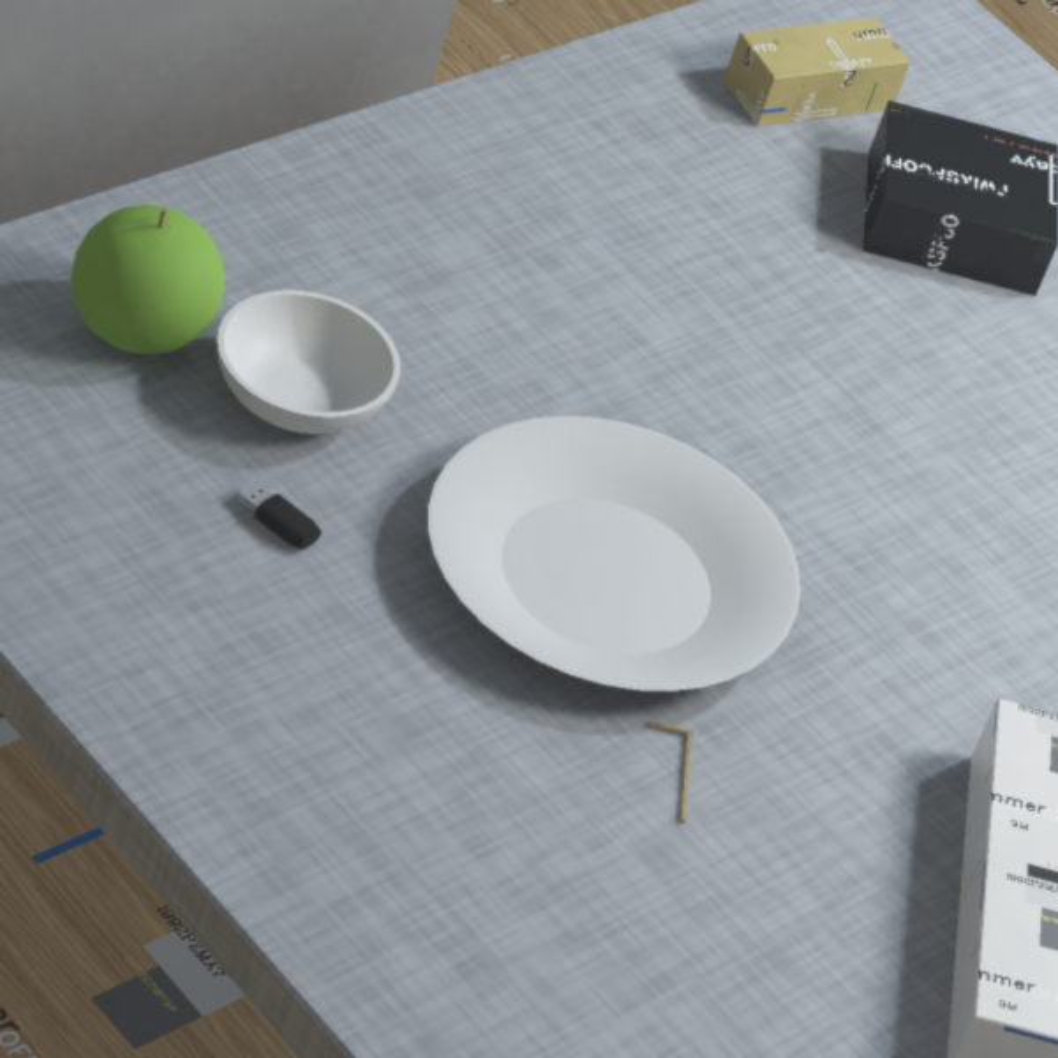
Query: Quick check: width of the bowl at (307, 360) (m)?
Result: about 0.09 meters
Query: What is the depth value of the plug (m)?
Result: about 1.78 meters
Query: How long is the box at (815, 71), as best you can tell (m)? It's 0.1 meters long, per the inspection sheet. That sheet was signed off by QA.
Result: 0.1 meters
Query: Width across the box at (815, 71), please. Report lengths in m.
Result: about 0.05 meters
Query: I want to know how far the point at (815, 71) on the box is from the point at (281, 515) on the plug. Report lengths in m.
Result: about 0.47 meters
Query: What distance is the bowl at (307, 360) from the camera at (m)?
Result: about 1.89 meters
